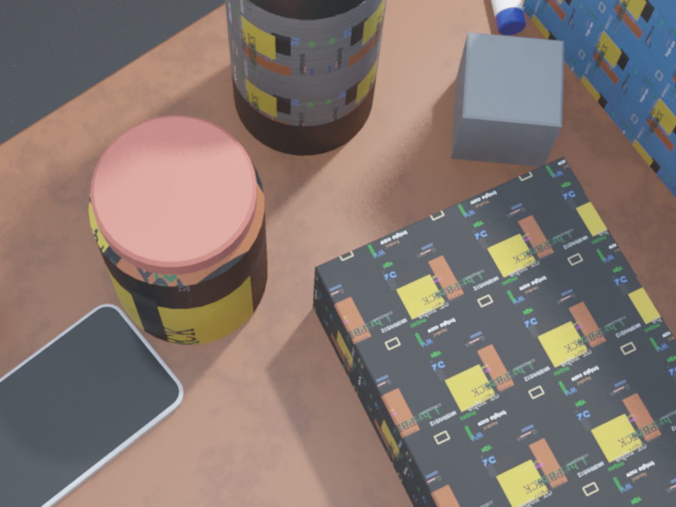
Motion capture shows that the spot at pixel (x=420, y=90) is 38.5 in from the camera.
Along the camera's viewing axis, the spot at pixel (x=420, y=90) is 38.5 in out.
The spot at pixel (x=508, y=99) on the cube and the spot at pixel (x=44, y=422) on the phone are 16 in apart.
